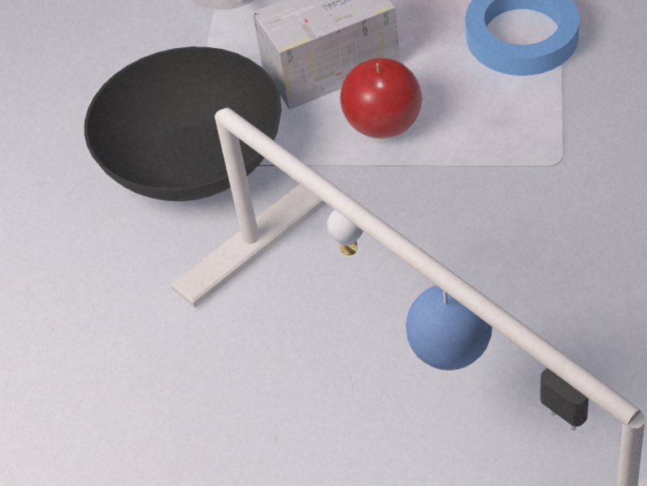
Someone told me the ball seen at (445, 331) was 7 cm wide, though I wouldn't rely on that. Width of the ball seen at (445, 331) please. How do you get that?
Distance ≈ 115.5 cm
Edge pixels: (410, 309), (477, 358)
Apparent size = √((477 - 410)² + (358 - 309)²) = 83 px
Focal length ≈ 1520 px
Actual size = distance · apparent size / focal length = 115.5 · 83 / 1520 = 6.3 cm
